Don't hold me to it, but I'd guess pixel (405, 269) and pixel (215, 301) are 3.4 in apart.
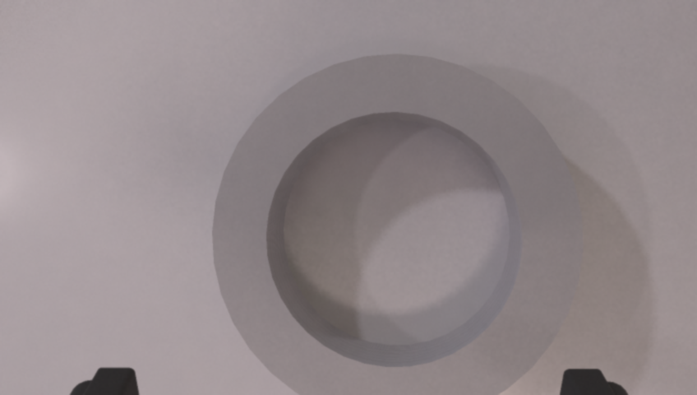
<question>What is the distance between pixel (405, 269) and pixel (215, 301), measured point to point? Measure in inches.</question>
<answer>2.6 in</answer>
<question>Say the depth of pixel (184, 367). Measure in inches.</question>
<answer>8.3 in</answer>
